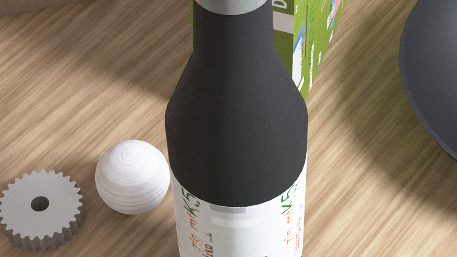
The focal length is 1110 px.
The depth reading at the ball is 22.5 in.
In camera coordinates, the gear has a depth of 23 in.
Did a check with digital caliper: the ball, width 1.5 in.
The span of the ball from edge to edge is 1.5 in.
